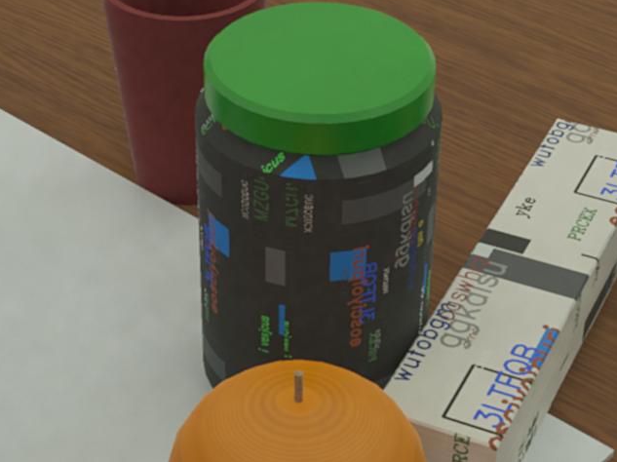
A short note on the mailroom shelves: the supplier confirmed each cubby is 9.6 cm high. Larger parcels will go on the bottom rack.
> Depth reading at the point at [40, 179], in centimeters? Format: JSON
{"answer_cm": 69.9}
